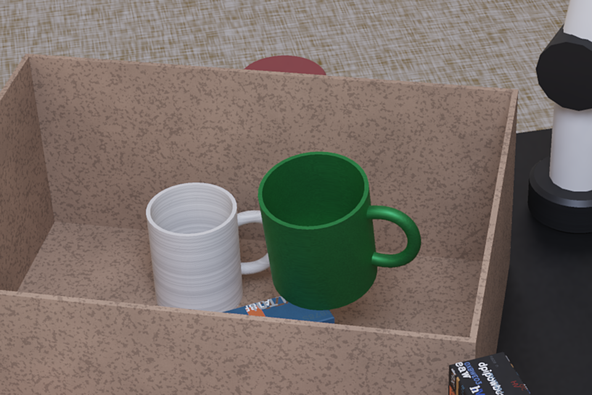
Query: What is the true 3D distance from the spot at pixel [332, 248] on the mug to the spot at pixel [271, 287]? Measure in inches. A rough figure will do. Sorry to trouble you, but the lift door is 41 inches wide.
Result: 8 inches
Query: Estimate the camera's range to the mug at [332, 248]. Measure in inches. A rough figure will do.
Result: 44 inches
